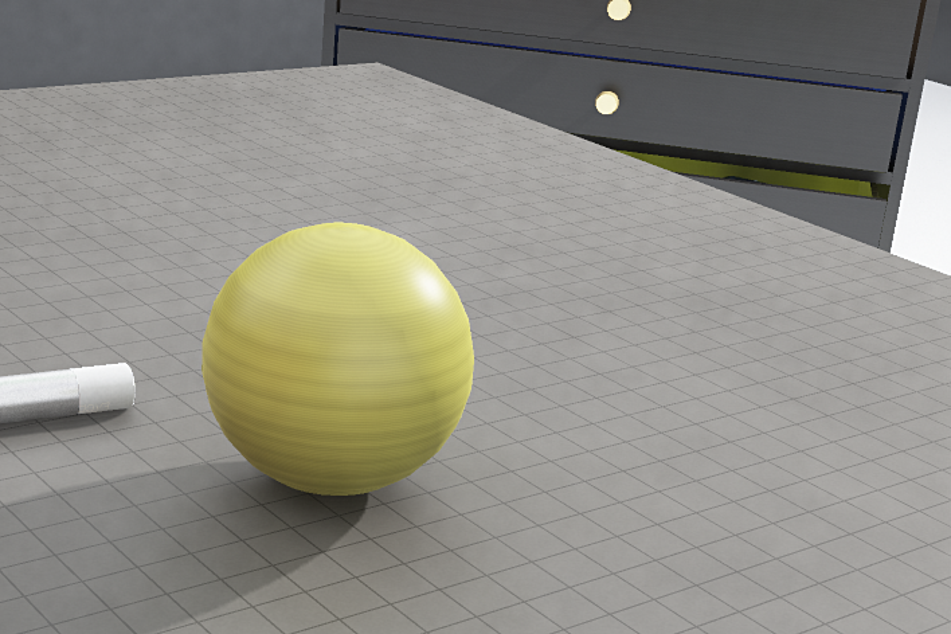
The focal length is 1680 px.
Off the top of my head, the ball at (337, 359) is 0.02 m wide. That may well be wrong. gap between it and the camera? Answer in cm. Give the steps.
True size ~ 5.5 cm
Endpoints: (242, 263), (433, 454)
Size in pixels = sqrt((433 - 242)**2 + (454 - 263)**2) = 270 px
Distance = focal length * true size / size in pixels = 1680 * 5.5 / 270 = 34.2 cm
